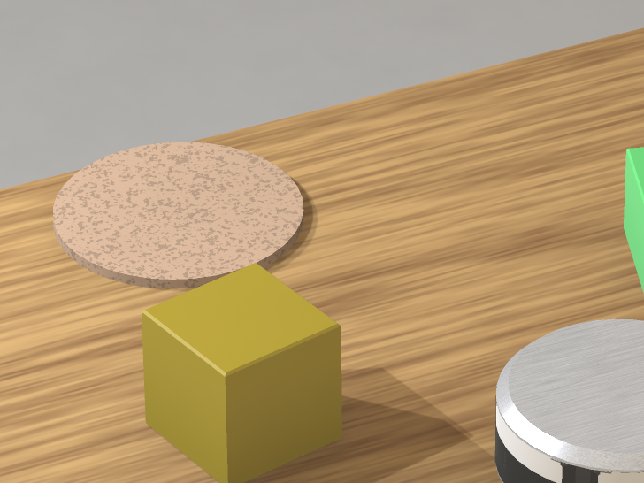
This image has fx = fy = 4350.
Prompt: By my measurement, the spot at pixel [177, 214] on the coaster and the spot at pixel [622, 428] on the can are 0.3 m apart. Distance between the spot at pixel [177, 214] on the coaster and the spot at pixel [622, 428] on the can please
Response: 0.3 m

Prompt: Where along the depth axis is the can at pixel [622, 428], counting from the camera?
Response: Approx. 1.82 m

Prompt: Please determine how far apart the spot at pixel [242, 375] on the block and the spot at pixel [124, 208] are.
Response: Approx. 0.22 m

